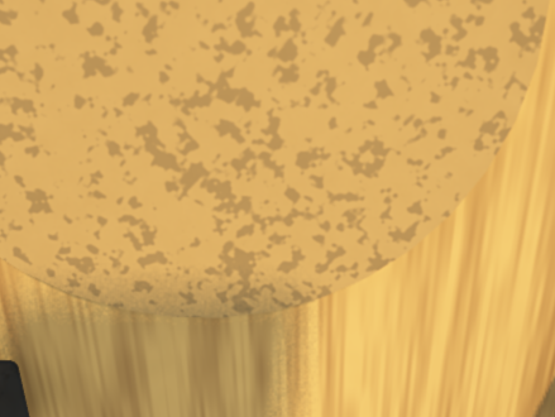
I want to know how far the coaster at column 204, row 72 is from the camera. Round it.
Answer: ~0.09 m
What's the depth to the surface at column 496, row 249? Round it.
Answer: ~0.1 m
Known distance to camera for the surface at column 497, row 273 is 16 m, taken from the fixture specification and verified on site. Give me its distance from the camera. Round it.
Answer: I think there's been a mix-up: it looks like 0.11 m, not 16 m.
